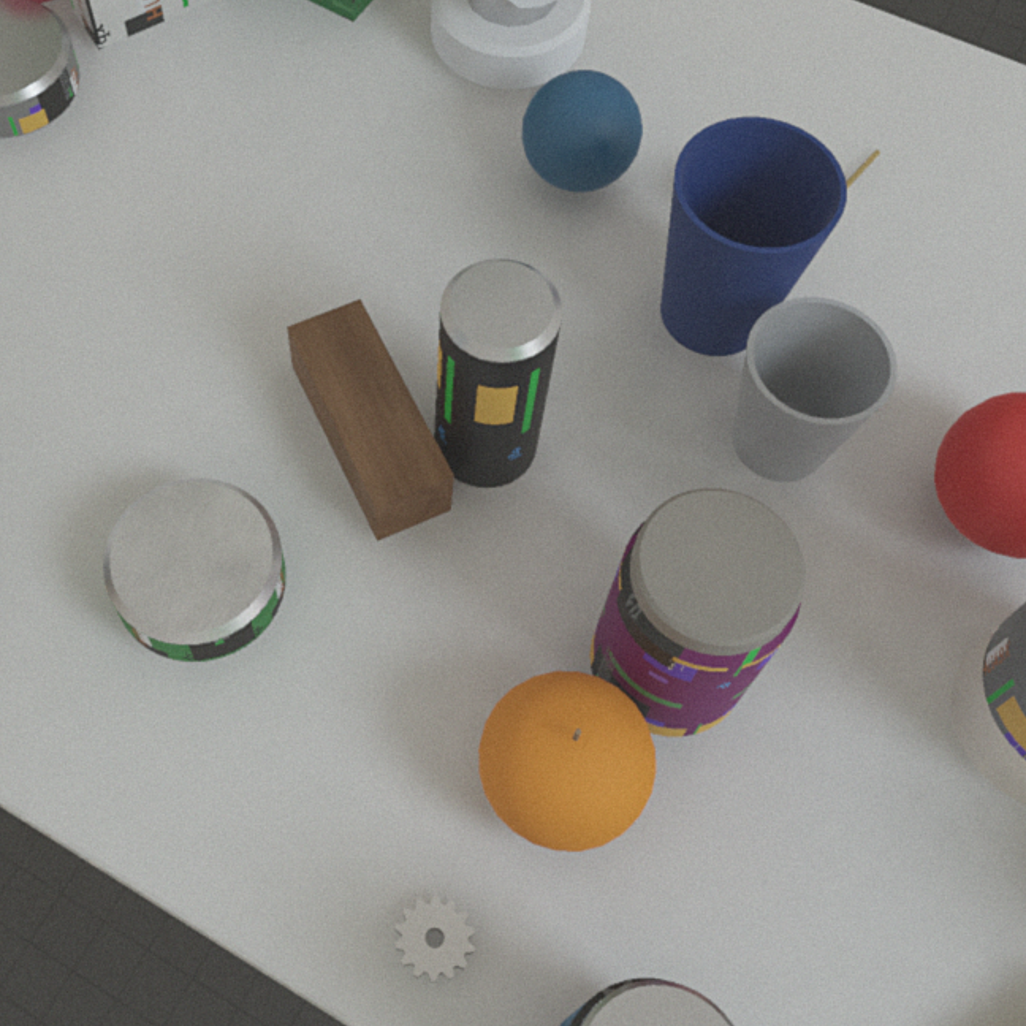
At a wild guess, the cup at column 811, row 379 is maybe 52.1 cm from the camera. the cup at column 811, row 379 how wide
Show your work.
Depth: about 66.8 cm
Edge pixels: (734, 447), (866, 315)
Apparent size = sqrt((866 - 734)^2 + (447 - 315)^2) = 187 px
Focal length: about 1370 px
Physical size = depth * apparent size / focal length = 66.8 * 187 / 1370 = 9.1 cm
